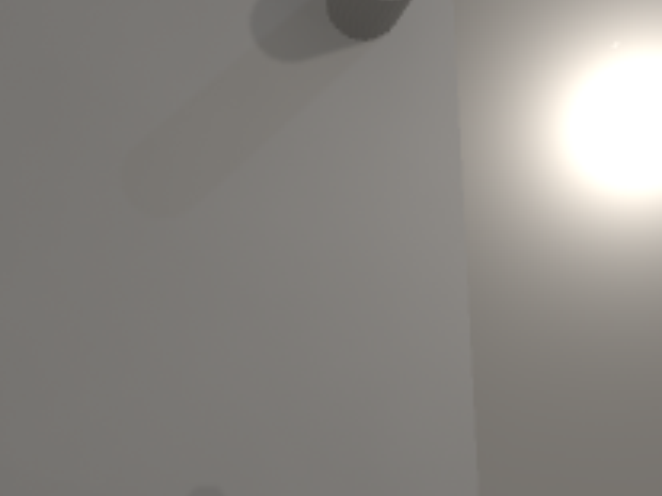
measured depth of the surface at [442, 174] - 0.213m
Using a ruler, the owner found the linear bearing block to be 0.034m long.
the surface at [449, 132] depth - 0.214m
